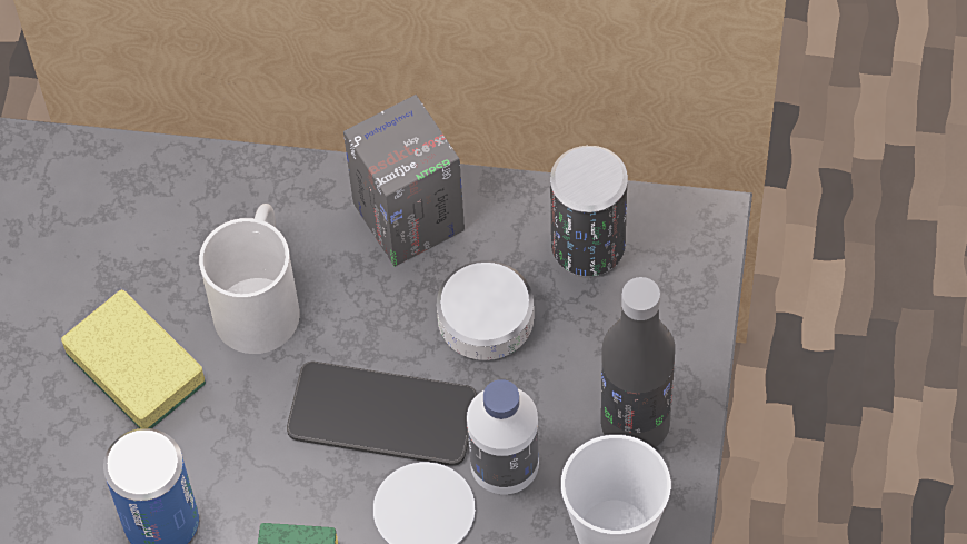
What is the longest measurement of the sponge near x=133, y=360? 0.12 m
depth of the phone 2.48 m
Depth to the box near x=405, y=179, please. 2.44 m
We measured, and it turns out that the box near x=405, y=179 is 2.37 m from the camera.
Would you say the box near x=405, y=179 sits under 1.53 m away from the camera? No
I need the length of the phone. 0.15 m
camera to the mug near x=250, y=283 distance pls 2.47 m
